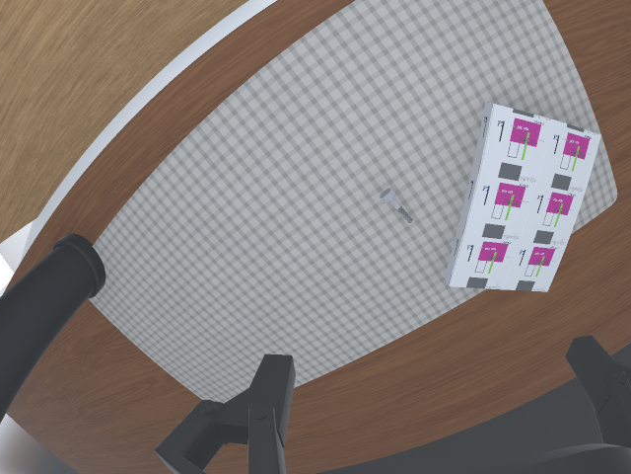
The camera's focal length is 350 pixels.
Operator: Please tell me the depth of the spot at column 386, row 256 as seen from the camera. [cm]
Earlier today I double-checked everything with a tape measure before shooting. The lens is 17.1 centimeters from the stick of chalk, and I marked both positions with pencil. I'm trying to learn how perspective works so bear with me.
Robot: 35.4
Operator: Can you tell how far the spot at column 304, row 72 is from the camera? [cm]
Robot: 28
